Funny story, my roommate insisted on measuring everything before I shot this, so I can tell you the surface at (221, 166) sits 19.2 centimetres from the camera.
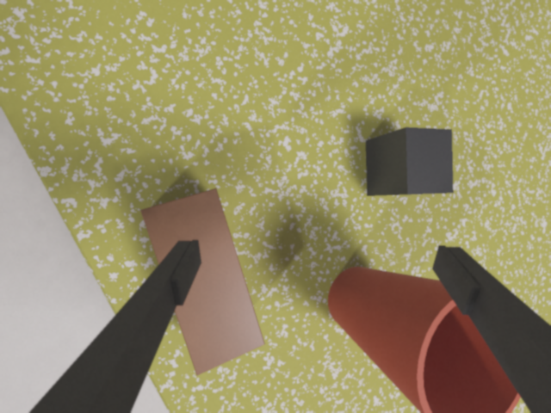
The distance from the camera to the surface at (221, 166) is 19.2 centimetres.
